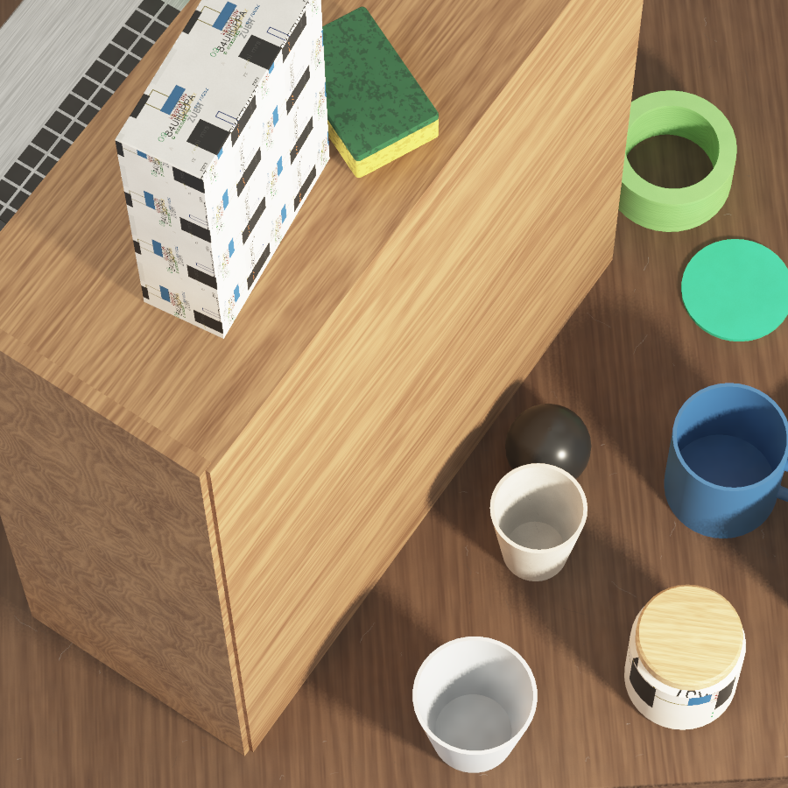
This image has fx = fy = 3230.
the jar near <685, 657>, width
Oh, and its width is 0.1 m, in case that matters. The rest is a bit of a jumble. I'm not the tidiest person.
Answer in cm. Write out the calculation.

True size ≈ 10.0 cm, as given
So the width is 10.0 cm.
